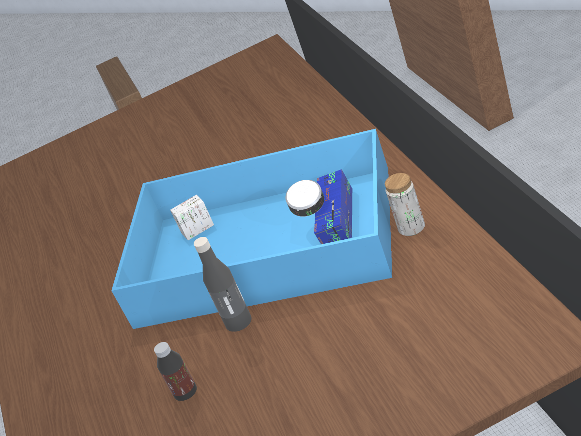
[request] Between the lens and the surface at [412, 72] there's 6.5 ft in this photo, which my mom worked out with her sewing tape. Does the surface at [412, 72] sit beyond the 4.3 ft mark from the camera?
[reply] yes
